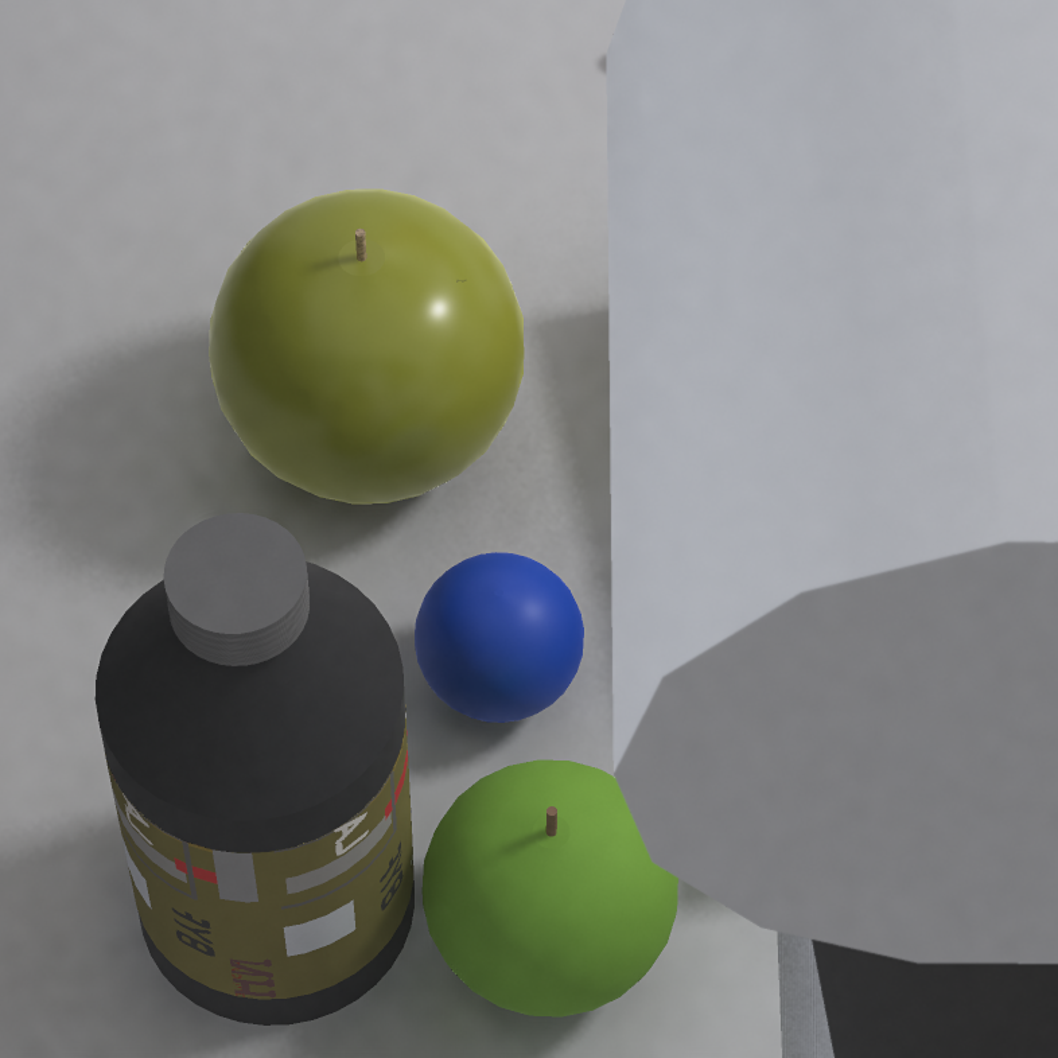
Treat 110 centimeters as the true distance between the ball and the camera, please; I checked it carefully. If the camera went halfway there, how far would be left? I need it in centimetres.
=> 55
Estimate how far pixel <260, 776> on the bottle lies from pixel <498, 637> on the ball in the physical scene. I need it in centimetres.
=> 16.1
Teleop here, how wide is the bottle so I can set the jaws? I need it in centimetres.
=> 8.8
